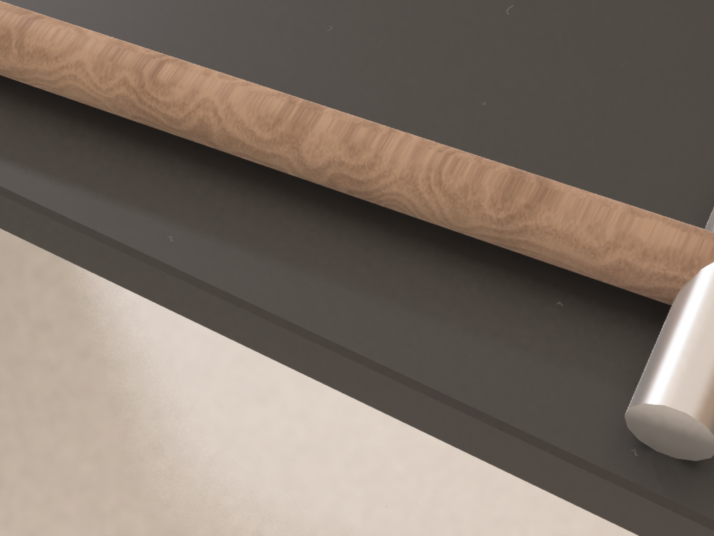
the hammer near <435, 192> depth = 45.4 centimetres
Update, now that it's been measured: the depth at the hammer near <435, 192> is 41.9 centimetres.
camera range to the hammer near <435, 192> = 41.9 centimetres
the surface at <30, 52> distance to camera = 46 centimetres
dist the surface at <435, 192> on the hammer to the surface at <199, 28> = 11.8 centimetres
